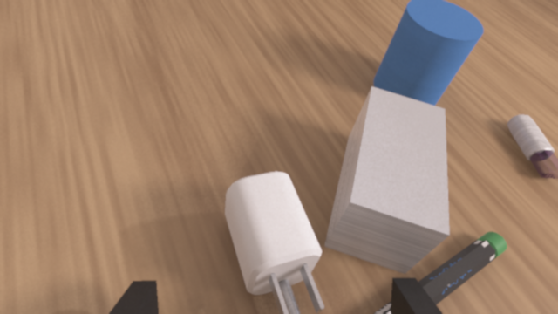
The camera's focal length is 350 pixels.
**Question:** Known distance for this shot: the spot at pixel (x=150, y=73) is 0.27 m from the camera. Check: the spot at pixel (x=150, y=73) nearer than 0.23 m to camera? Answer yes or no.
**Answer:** No.

